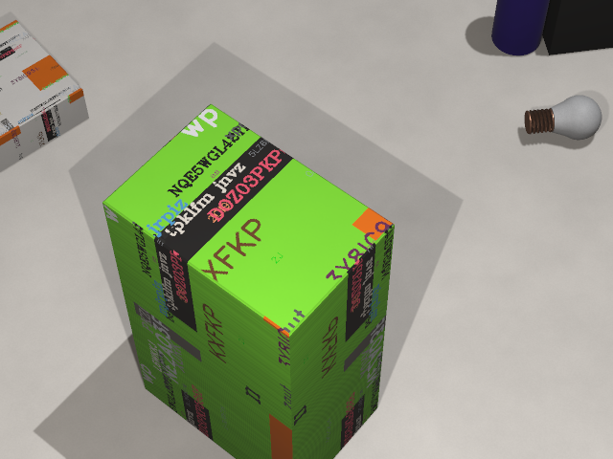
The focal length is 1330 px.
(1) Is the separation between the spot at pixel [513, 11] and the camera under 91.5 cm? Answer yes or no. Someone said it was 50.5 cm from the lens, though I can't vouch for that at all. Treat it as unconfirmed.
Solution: yes
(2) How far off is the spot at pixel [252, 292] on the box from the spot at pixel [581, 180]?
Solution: Roughly 29.6 cm in a straight line.
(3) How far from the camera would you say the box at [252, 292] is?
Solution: The camera is 50.9 cm from the box at [252, 292].
